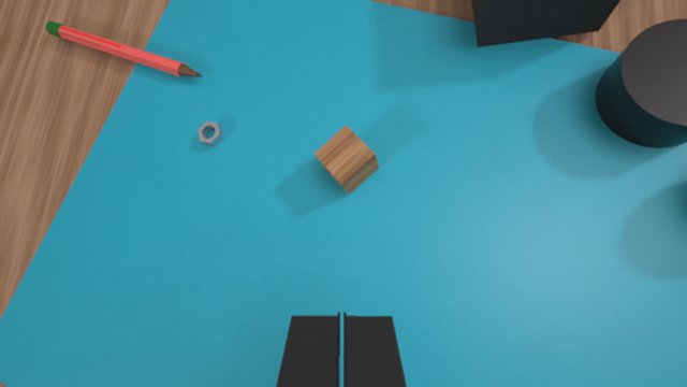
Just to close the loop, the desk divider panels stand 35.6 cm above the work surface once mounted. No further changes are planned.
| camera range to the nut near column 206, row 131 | 22.9 cm |
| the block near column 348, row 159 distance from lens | 18.7 cm |
